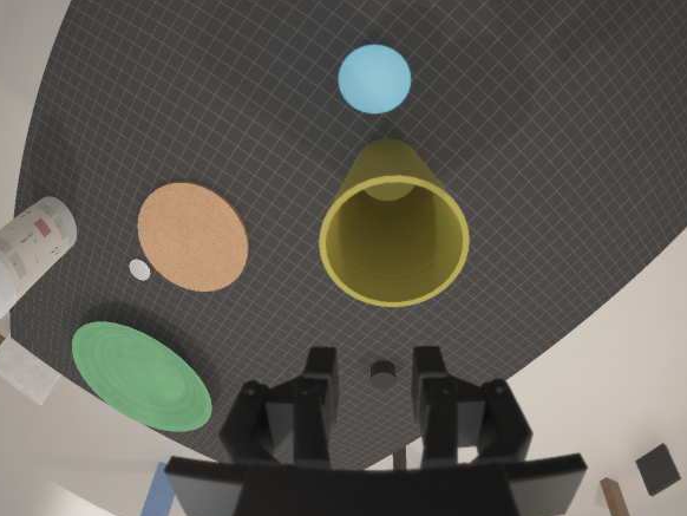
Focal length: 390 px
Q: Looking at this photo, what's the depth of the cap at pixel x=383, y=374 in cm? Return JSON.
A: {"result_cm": 36.1}
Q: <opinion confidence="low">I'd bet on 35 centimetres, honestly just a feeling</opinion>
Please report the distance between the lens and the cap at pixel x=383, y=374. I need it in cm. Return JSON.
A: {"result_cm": 36.1}
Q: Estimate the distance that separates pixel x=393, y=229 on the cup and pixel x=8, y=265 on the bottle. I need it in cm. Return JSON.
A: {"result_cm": 30.3}
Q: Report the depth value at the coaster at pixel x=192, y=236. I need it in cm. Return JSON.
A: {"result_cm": 30.9}
